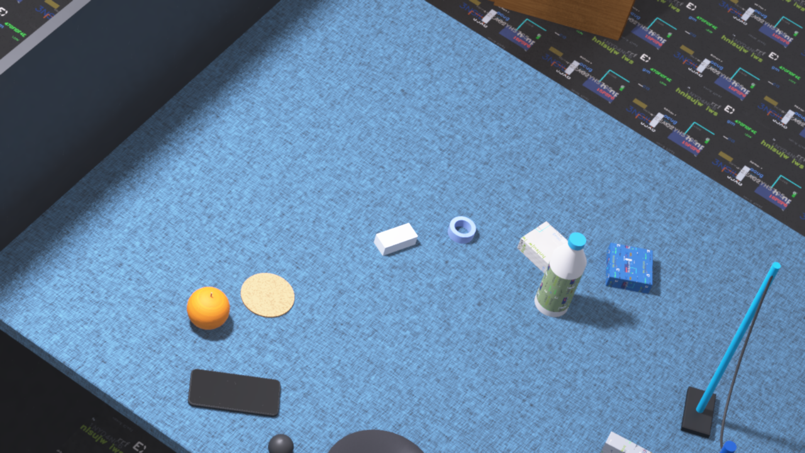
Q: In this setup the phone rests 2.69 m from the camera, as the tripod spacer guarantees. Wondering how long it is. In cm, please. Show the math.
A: Depth ≈ 269.0 cm (given)
Endpoints: (189, 386), (279, 398)
Size in the image = √((279 − 189)² + (398 − 386)²) = 91 px
Focal length ≈ 2210 px
True size = depth × size in the image / focal length = 269.0 × 91 / 2210 = 11.1 cm
